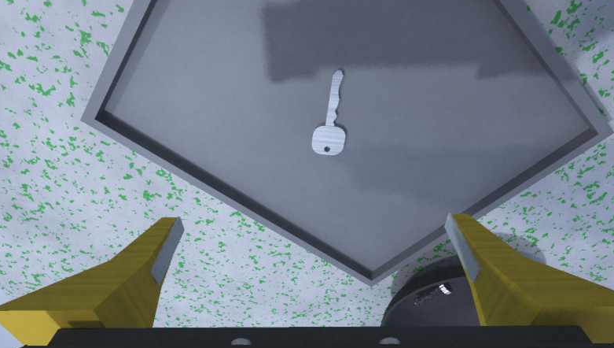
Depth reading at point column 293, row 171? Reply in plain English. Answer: Estimated at 21 cm.
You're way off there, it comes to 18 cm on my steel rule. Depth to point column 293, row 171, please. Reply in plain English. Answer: You said it's 18 cm.
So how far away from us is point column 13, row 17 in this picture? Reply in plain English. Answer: Depth: 13.6 cm.
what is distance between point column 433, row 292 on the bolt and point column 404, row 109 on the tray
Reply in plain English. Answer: 15.1 cm
